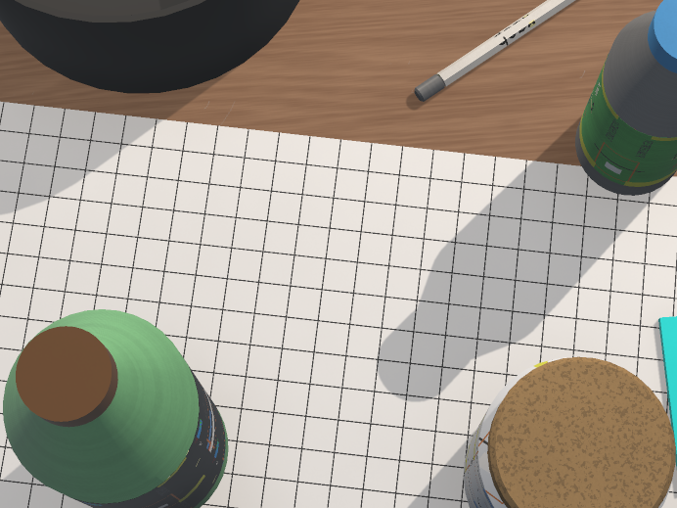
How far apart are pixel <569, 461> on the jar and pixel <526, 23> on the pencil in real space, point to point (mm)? Roughly 244 mm.
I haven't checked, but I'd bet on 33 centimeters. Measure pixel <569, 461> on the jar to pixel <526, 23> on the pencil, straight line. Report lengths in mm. Roughly 244 mm.
